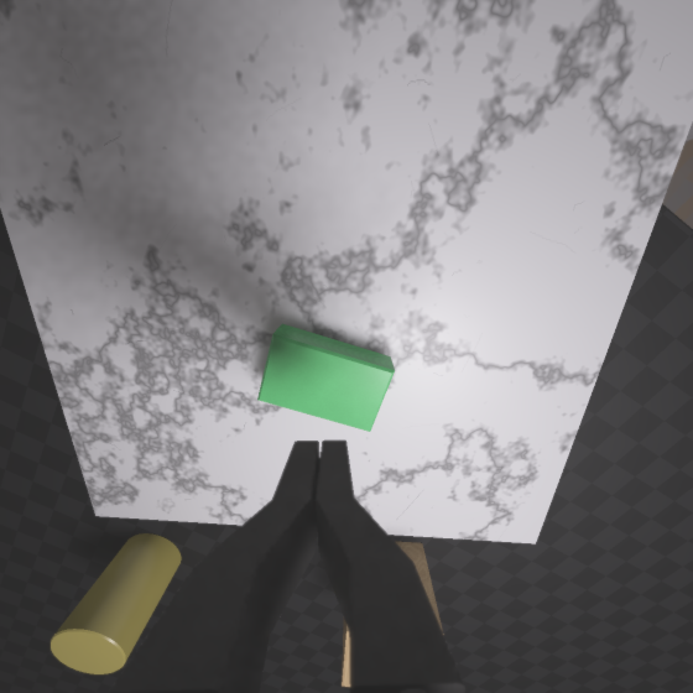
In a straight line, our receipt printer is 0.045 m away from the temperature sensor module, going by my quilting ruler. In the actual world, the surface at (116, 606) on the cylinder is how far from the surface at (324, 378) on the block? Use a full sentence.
The surface at (116, 606) on the cylinder and the surface at (324, 378) on the block are 0.211 m apart.
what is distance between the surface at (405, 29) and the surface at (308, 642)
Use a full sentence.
Going straight from the surface at (405, 29) to the surface at (308, 642) covers 0.459 m.
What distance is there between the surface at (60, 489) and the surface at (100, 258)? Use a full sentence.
Measured in 3D, the distance from the surface at (60, 489) to the surface at (100, 258) is 0.19 m.
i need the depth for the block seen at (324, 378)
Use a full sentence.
The block seen at (324, 378) sits 0.157 m from the camera.
